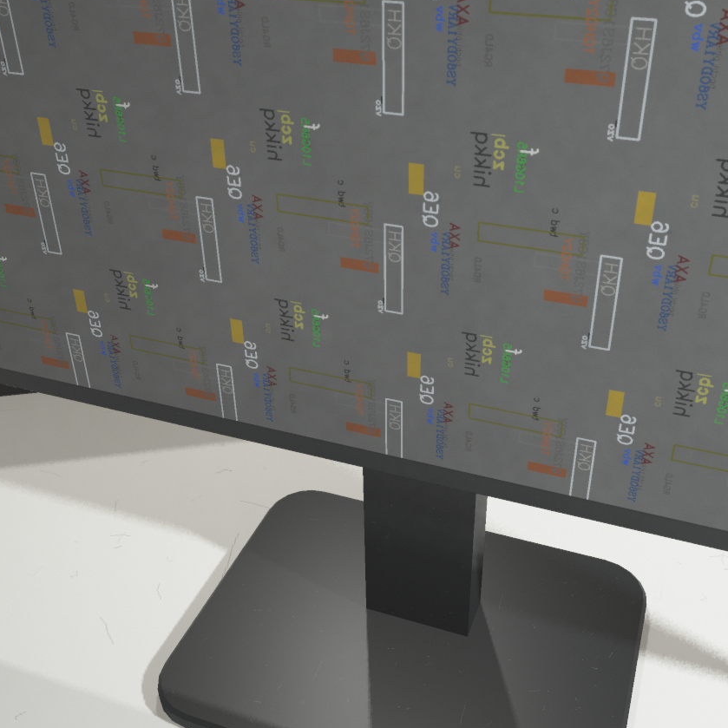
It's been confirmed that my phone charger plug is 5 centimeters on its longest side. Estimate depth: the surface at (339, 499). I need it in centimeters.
56.6 centimetres.
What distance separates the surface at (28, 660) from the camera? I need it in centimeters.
48.3 centimetres.
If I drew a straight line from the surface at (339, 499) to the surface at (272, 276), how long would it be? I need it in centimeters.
21.4 centimetres.
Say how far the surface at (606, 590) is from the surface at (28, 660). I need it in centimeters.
30.3 centimetres.
